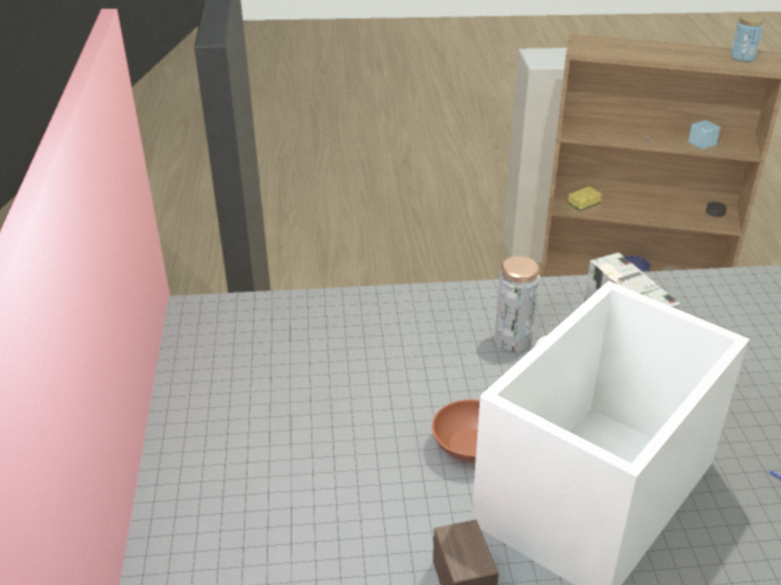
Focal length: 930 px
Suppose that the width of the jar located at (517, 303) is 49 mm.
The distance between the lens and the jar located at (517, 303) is 1205 mm.
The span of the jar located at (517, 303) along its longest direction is 132 mm.
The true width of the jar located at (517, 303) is 49 mm.
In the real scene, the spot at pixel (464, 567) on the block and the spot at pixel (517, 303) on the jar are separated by 409 mm, point to point.
